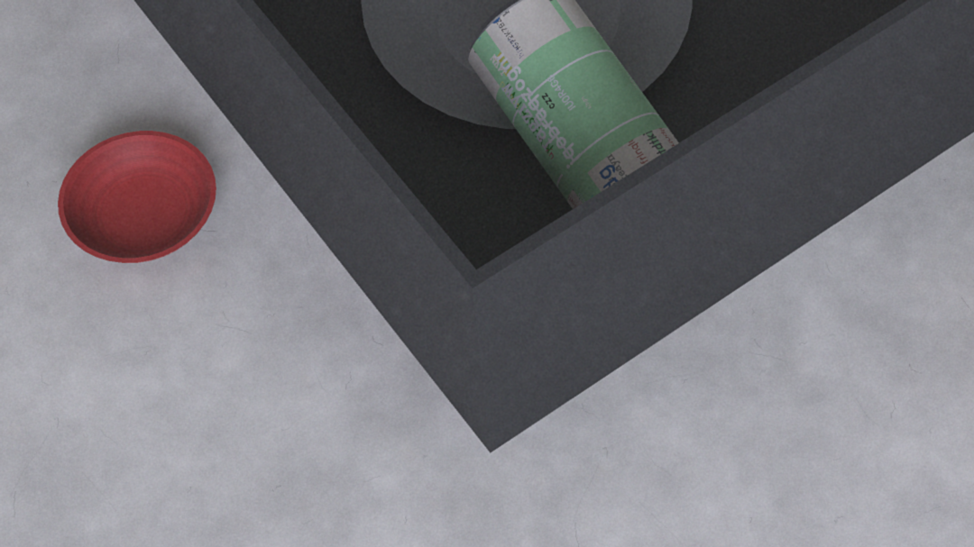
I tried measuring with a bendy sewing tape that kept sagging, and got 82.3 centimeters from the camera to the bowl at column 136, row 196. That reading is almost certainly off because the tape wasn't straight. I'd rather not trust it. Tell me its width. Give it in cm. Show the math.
Depth ≈ 91.9 cm
Edge pixels: (59, 196), (215, 196)
Size in pixels = 215 − 59 = 156 px
Focal length ≈ 1680 px
True size = depth × size in pixels / focal length = 91.9 × 156 / 1680 = 8.5 cm
